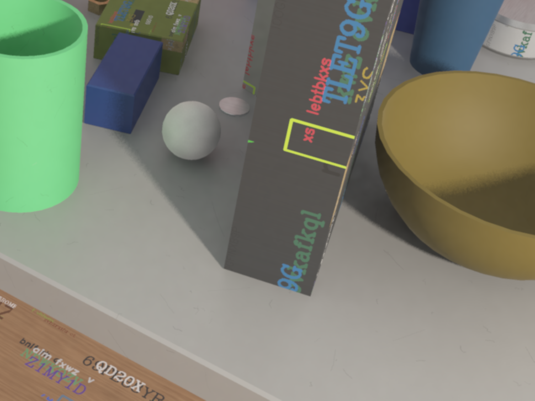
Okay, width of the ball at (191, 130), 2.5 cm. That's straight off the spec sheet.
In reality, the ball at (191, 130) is 2.5 cm wide.
